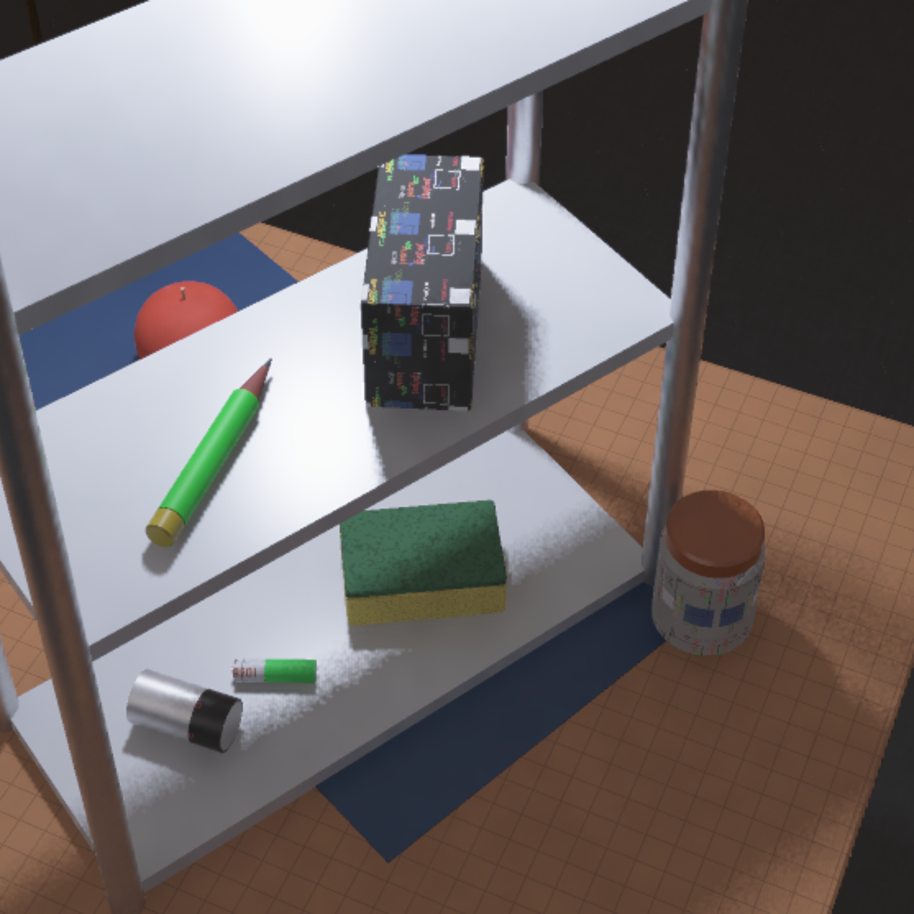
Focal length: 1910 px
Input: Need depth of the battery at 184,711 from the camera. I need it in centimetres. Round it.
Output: 112 centimeters
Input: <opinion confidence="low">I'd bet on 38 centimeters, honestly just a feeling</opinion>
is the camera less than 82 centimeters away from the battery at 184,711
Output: nope
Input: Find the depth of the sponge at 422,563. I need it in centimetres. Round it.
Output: 119 centimeters
